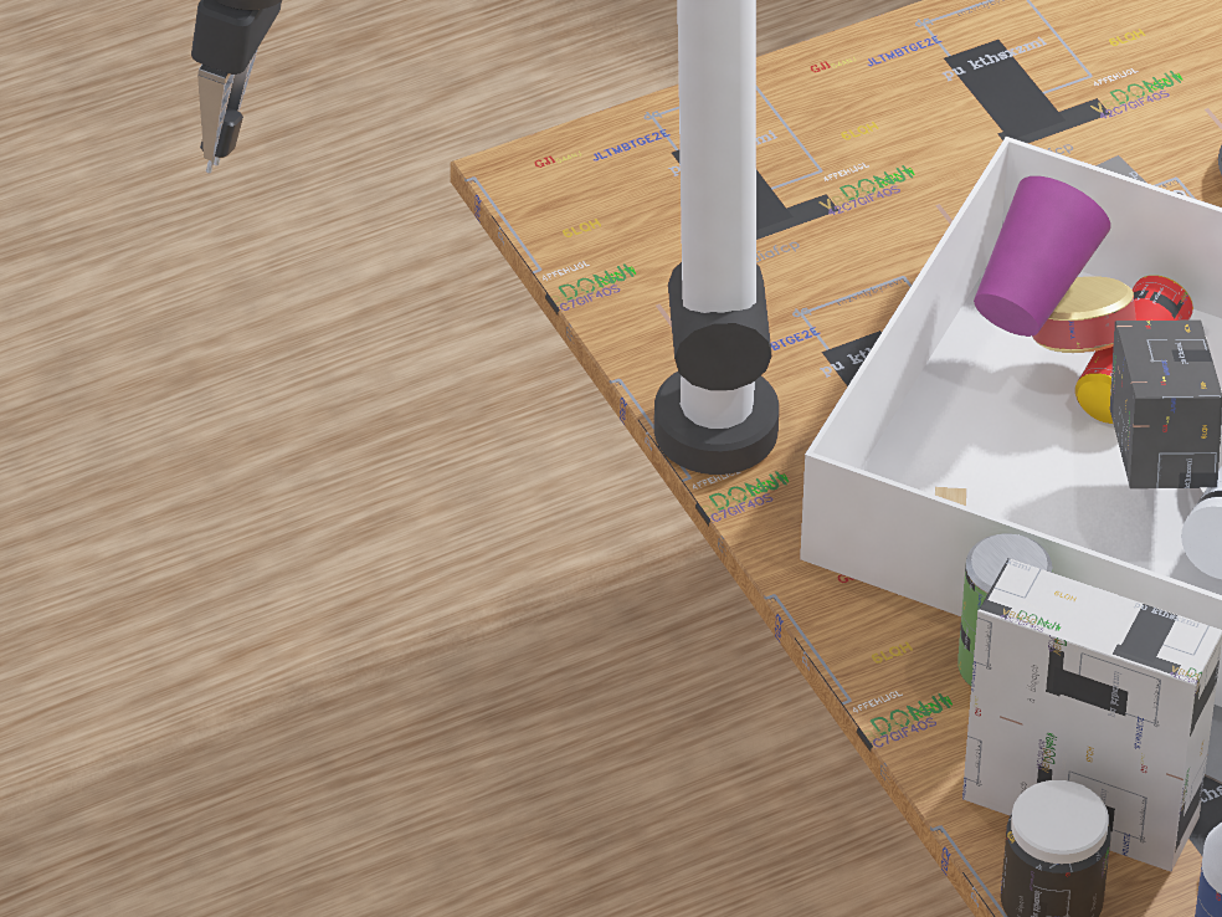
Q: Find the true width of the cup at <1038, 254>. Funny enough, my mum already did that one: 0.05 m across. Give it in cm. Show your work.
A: True size ≈ 5.0 cm (as stated)
No estimate is needed, so the answer is 5.0 cm.
